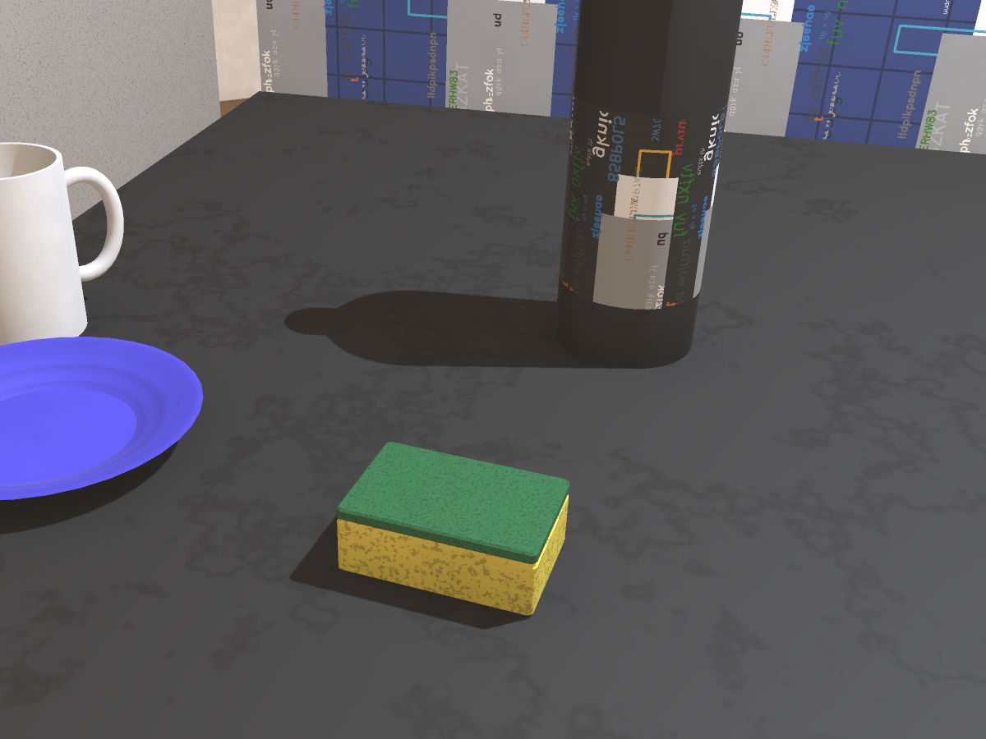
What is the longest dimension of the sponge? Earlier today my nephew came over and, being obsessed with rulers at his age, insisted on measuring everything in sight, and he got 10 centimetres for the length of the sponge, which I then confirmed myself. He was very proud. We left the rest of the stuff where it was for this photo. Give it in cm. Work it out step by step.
Physical size = 10.0 cm (as stated)
No estimate is needed, so the answer is 10.0 cm.
